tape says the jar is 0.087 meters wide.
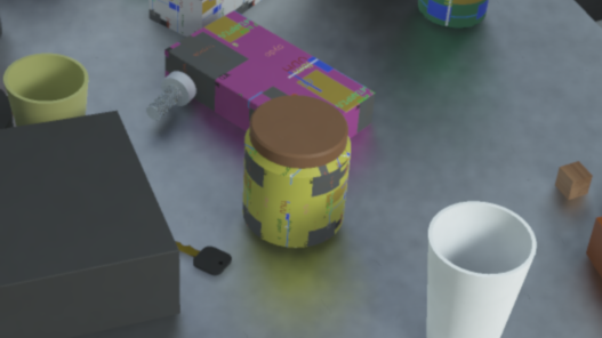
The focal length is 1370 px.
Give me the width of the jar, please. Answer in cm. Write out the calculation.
True size ≈ 8.7 cm (from the question)
So the width is 8.7 cm.
